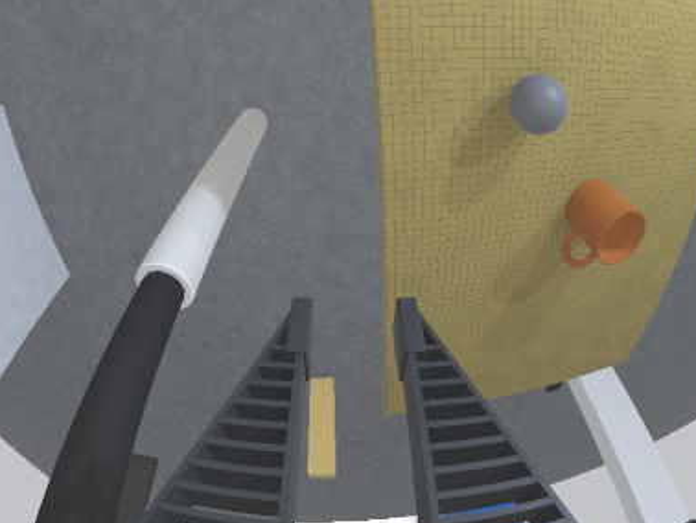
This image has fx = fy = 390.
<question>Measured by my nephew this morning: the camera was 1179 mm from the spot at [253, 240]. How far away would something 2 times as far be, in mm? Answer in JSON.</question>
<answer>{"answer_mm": 2358}</answer>
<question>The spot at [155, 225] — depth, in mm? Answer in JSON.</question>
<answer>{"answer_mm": 1134}</answer>
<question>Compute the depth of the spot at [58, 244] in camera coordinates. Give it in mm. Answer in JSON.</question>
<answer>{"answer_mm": 1170}</answer>
